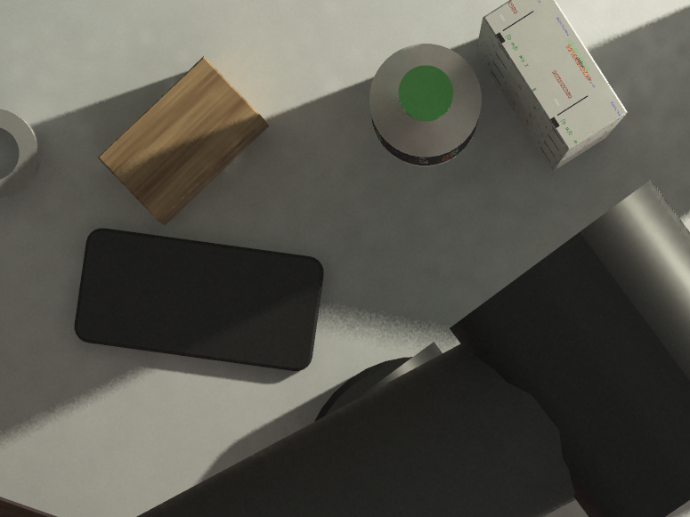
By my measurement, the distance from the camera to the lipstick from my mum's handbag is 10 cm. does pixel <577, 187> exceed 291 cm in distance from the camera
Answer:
no
